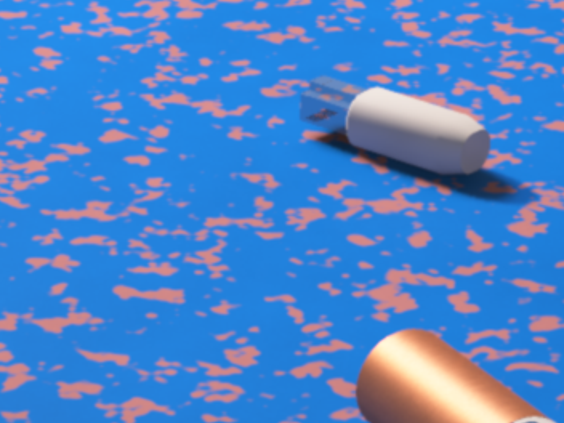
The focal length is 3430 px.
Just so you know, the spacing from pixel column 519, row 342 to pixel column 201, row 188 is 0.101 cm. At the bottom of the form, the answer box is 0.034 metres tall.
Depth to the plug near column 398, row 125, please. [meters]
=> 0.778 metres.
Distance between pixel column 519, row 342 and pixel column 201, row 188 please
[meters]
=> I think there's been a mix-up: it looks like 0.101 metres, not 0.101 cm.
